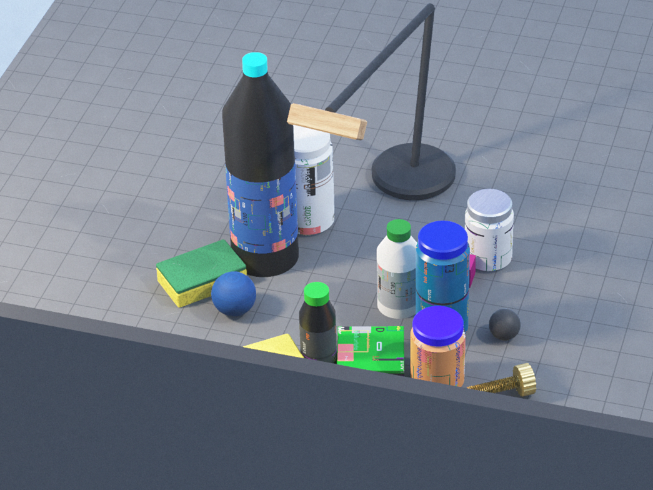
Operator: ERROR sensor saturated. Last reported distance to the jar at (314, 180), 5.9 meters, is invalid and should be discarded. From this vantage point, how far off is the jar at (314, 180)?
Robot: ~2.94 meters
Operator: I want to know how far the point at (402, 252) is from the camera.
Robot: ~2.81 meters
